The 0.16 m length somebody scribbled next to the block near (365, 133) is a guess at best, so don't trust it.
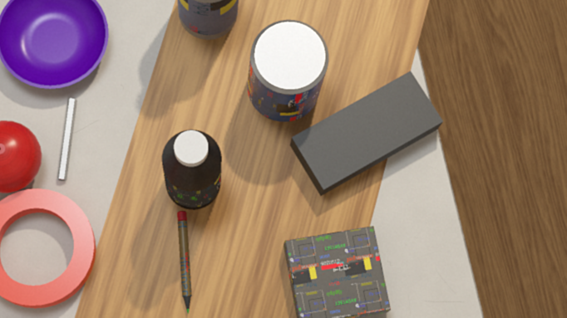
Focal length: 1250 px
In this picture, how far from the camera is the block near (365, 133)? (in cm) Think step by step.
True size: about 14.3 cm
Edges: (303, 168), (428, 97)
Size in the image = sqrt((428 - 303)^2 + (168 - 97)^2) = 144 px
Depth = focal length * true size / size in the image = 1250 * 14.3 / 144 = 124.1 cm
